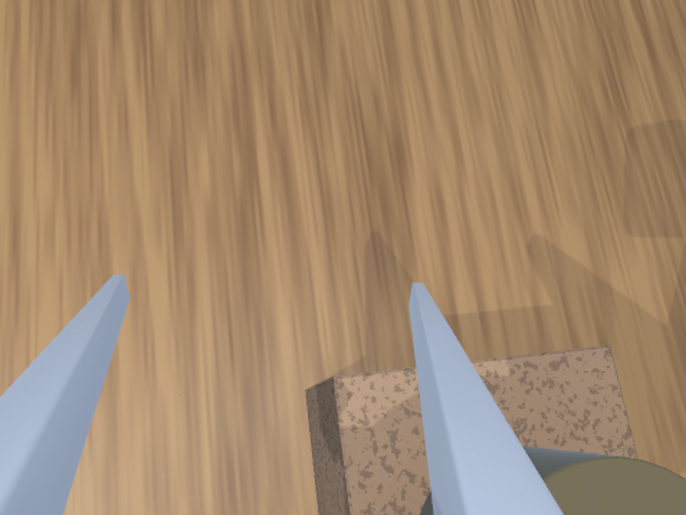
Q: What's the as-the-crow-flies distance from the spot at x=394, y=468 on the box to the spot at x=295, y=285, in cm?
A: 12.1 cm
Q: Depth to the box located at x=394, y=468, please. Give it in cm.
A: 17 cm
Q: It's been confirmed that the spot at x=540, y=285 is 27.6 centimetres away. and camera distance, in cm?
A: 27.6 cm
